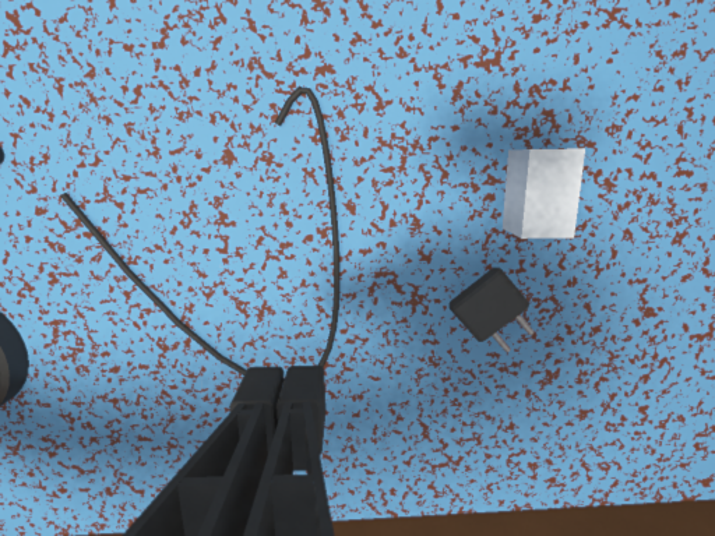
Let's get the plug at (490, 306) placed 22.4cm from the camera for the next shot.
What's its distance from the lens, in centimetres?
26.2

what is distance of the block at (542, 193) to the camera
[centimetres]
22.4

